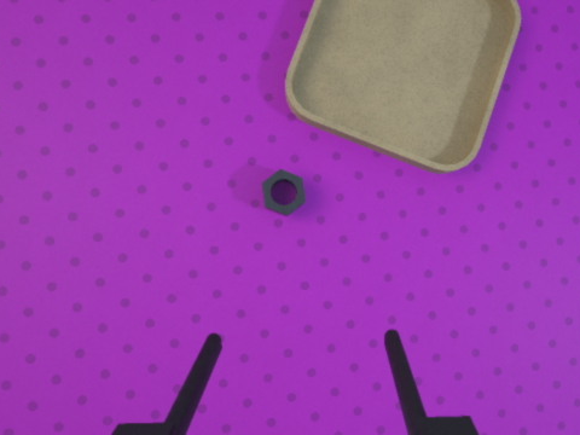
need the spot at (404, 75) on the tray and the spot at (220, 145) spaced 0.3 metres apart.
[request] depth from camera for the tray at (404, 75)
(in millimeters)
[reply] 395
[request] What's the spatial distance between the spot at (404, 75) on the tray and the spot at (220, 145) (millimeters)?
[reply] 200
